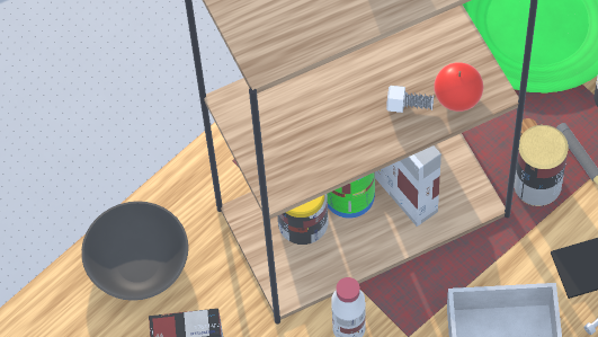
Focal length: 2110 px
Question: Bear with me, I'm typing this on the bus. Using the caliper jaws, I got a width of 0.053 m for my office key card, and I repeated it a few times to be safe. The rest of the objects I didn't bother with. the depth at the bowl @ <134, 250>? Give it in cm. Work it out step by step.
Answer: Physical size ≈ 13.7 cm
Edges: (89, 227), (180, 273)
Size in pixels = √((180 − 89)² + (273 − 227)²) = 102 px
Distance = focal length × physical size ÷ size in pixels = 2110 × 13.7 ÷ 102 = 283.4 cm
